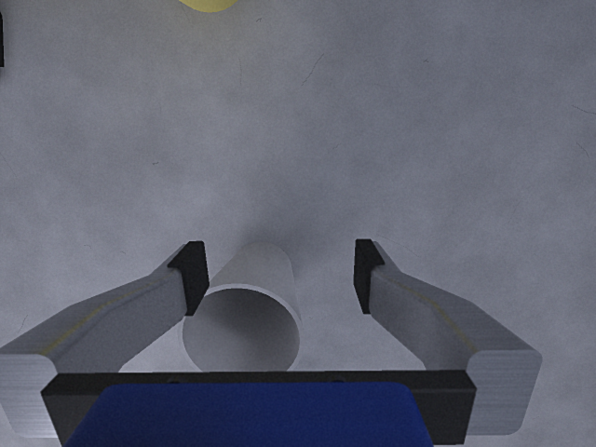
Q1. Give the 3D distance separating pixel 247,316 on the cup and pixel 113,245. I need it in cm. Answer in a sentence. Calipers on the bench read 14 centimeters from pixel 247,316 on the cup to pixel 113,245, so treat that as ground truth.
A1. I get 14 centimeters.

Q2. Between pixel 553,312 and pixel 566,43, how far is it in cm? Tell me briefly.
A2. 23.2 centimeters

